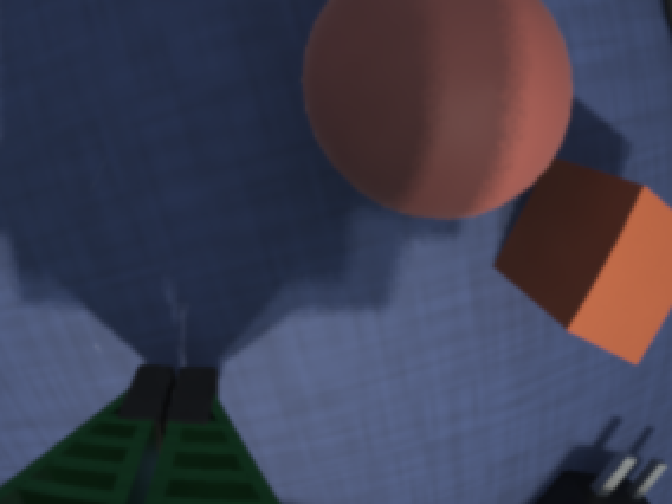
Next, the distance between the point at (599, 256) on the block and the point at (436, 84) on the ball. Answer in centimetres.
4.5
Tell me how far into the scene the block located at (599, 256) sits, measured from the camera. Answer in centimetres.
7.2
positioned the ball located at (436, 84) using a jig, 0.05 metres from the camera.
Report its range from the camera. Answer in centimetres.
5
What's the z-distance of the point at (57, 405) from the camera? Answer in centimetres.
10
